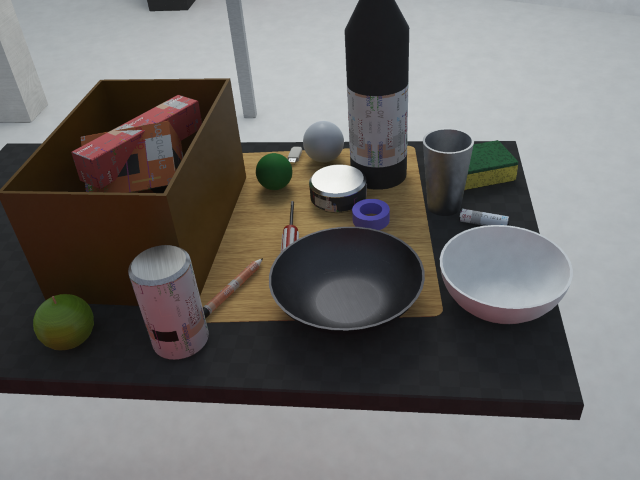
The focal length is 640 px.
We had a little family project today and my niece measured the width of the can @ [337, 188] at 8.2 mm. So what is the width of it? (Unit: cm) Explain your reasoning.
8.2 mm can't be right, so I'll go by the picture.
Depth ≈ 93.7 cm
Endpoints: (310, 188), (366, 188)
Span in the image = 366 - 310 = 56 px
Real span = depth · span in the image / focal length = 93.7 · 56 / 640 = 8.2 cm
